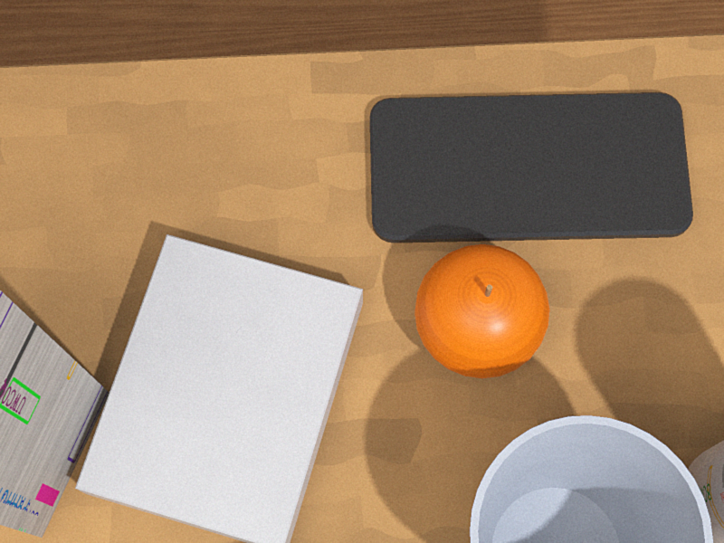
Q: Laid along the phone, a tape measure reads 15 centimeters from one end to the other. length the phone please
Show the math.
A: Real size = 15.0 cm (from the question)
There's nothing to calculate: the length is 15.0 cm.
